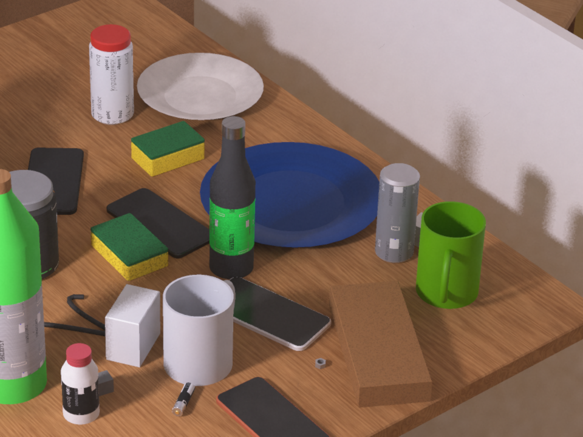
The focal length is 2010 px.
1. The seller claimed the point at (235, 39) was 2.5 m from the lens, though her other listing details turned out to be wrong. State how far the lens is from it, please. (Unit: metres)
3.4 m
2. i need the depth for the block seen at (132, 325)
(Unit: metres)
2.5 m
